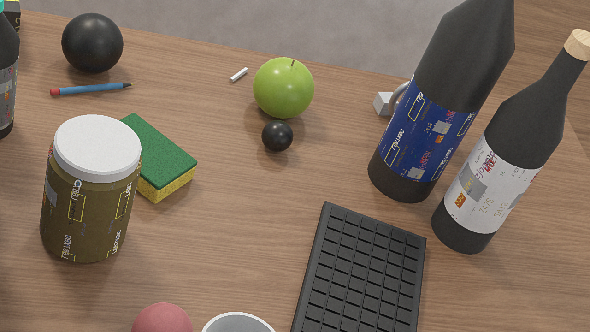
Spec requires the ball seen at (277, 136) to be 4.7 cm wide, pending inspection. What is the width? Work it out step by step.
Depth ~ 98.4 cm
Edge pixels: (266, 147), (288, 125)
Size in the image = sqrt((288 - 266)**2 + (147 - 125)**2) = 31 px
Focal length ~ 800 px
Physical size = depth * size in the image / focal length = 98.4 * 31 / 800 = 3.8 cm
